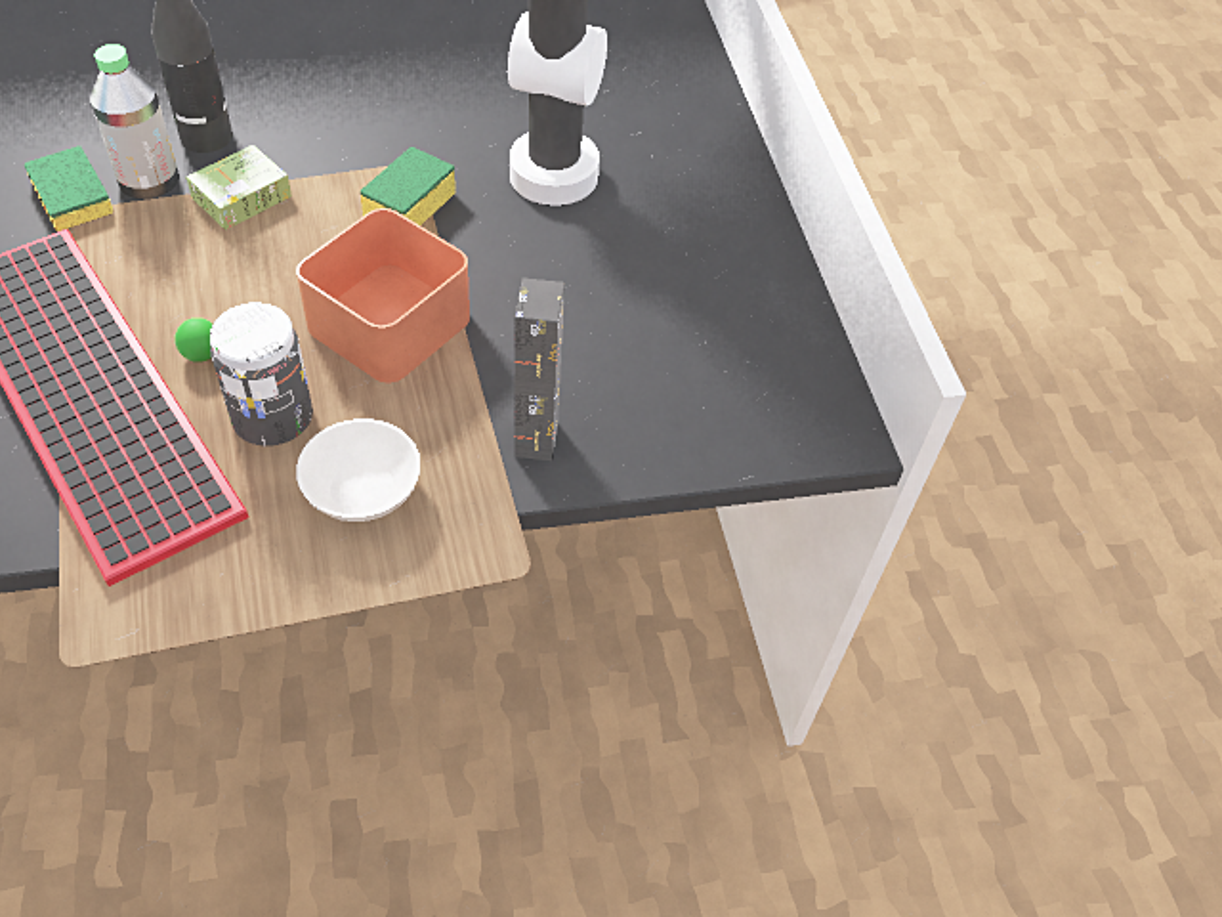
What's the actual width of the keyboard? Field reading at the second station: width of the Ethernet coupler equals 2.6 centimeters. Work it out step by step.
Distance from the camera: about 110.8 cm
Opposite edges: (27, 433), (153, 366)
Span in the image = sqrt((153 - 27)^2 + (433 - 366)^2) = 143 px
Focal length: about 1180 px
Real span = distance from the camera * span in the image / focal length = 110.8 * 143 / 1180 = 13.4 cm
